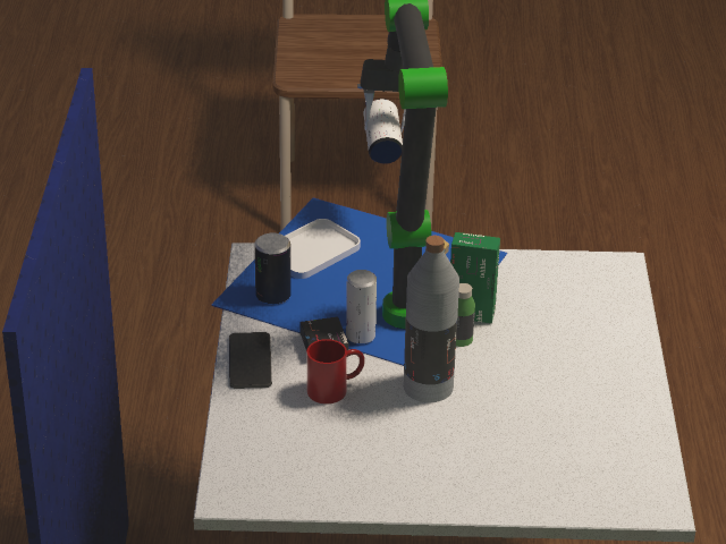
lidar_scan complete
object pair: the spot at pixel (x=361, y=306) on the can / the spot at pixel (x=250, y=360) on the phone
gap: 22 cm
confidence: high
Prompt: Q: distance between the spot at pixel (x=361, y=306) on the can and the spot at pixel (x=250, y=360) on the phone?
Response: Going straight from the spot at pixel (x=361, y=306) on the can to the spot at pixel (x=250, y=360) on the phone covers 22 cm.

